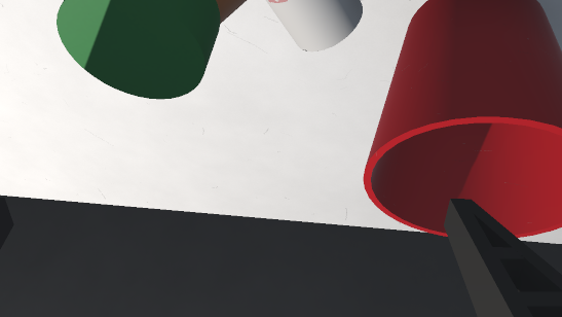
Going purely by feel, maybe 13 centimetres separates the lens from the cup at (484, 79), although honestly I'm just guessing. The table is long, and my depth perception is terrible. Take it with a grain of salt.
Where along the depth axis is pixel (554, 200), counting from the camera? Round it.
~22 centimetres
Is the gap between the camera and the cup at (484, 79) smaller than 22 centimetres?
yep
